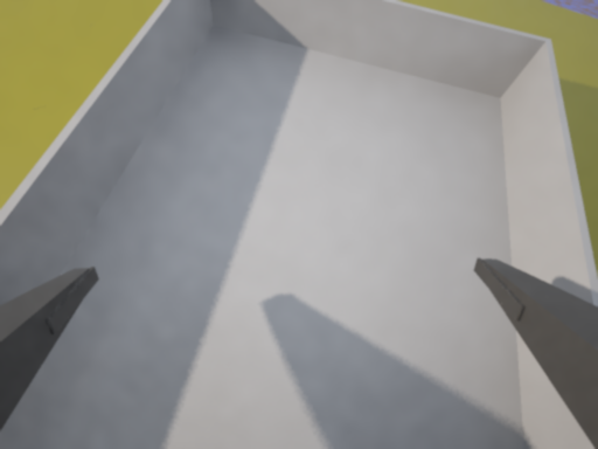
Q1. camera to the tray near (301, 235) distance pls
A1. 0.141 metres

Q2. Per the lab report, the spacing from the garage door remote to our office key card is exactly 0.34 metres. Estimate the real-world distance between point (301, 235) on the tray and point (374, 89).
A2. 0.1 metres

